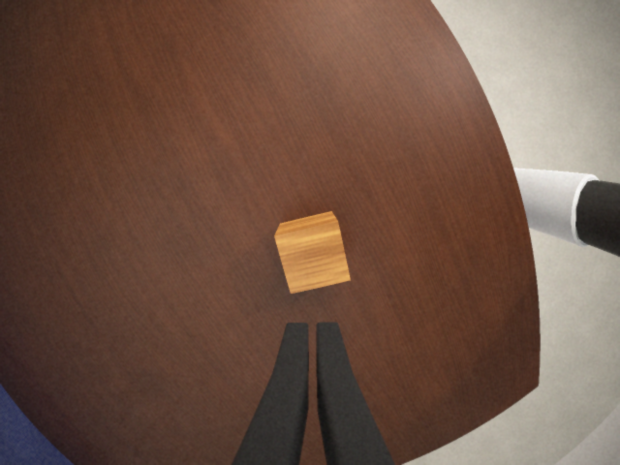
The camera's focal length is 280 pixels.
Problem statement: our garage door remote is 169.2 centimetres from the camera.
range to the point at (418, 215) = 22.6 centimetres.
